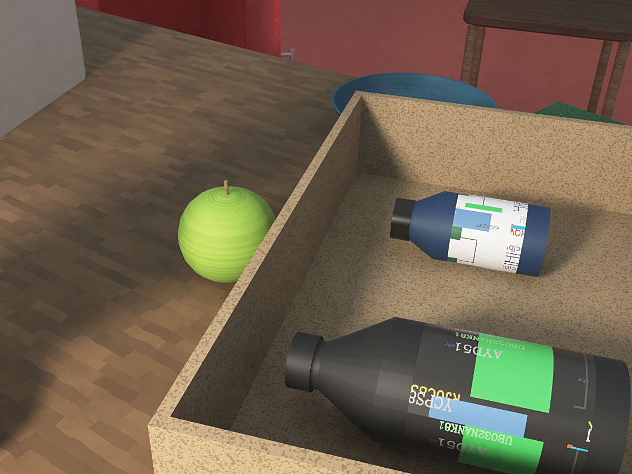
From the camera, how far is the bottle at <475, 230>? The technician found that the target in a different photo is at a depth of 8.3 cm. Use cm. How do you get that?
Actual span ≈ 10.4 cm
Opposite edges: (392, 217), (546, 242)
Apparent span = √((546 - 392)² + (242 - 217)²) = 156 px
Focal length ≈ 740 px
Depth = focal length × actual span / apparent span = 740 × 10.4 / 156 = 49.3 cm
